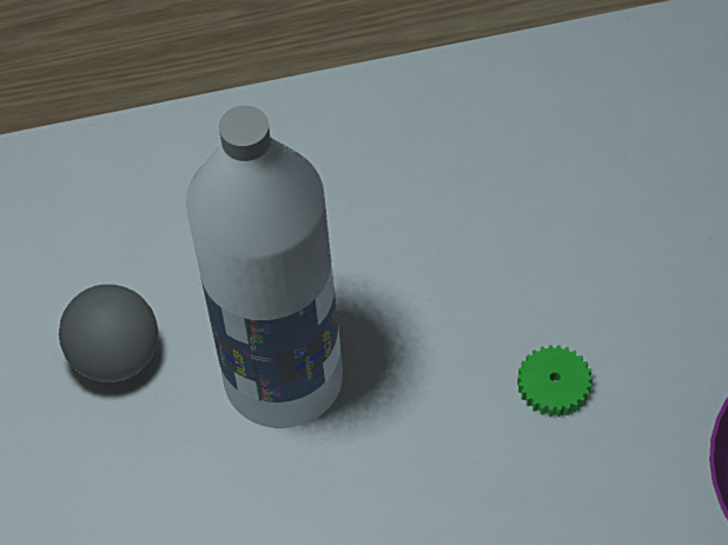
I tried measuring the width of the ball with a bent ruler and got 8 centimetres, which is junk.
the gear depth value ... 145 centimetres.
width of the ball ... 7 centimetres.
